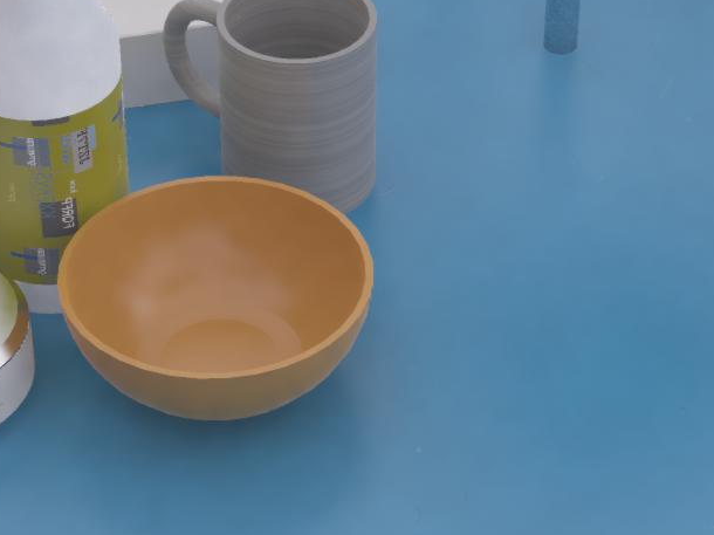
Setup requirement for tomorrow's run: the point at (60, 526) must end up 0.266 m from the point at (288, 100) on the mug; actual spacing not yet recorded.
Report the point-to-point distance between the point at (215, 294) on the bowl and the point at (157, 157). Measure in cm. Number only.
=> 10.4
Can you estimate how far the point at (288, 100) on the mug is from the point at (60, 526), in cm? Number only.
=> 20.3
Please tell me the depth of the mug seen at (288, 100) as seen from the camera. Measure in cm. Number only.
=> 100.5
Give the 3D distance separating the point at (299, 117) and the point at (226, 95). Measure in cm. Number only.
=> 3.5
